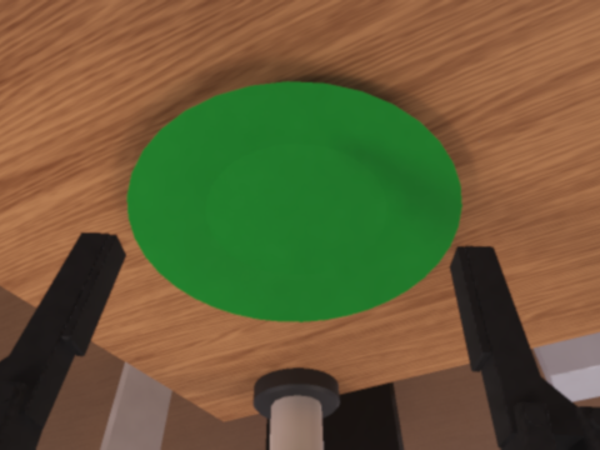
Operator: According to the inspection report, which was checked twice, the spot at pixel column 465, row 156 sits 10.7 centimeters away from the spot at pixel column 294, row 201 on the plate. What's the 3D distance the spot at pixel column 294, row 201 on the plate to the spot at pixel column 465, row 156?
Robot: I get 10.7 centimeters.
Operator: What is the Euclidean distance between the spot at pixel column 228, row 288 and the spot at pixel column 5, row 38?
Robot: I get 19.7 centimeters.
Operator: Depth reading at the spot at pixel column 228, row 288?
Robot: Depth: 33.2 centimeters.
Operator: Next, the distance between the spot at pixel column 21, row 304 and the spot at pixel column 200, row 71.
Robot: 203.6 centimeters
